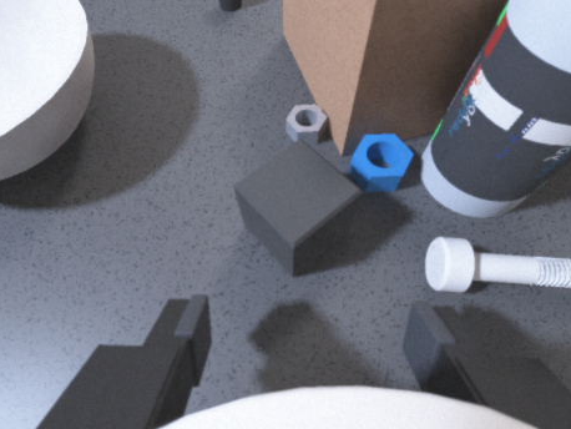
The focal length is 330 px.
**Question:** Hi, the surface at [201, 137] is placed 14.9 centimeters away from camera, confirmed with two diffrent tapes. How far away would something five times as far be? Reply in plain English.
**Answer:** That would be 74.5 centimeters.

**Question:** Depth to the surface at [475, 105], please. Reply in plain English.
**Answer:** Measured from the camera, the surface at [475, 105] is 10 centimeters away.

